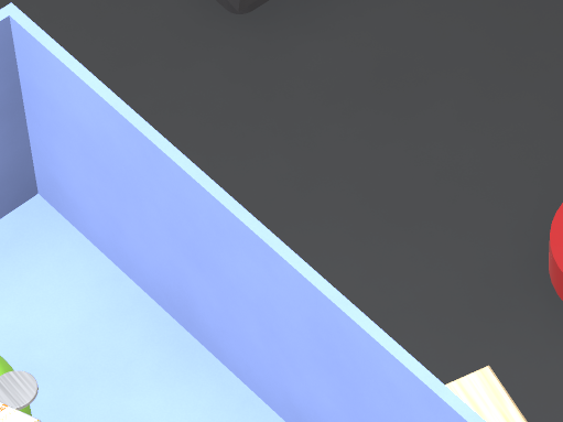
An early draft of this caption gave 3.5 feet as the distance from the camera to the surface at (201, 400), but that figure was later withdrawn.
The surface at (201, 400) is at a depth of 4.2 feet.
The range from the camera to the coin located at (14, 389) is 4 feet.
